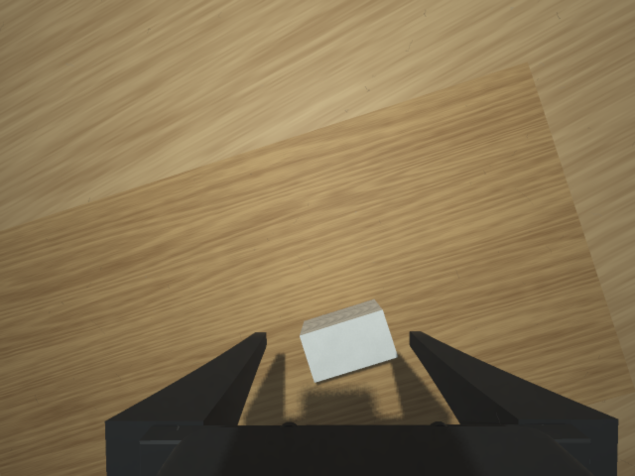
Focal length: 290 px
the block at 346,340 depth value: 21.6 cm
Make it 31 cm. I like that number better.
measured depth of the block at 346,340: 21.6 cm
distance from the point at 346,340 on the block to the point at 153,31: 32.1 cm
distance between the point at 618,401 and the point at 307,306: 27.7 cm
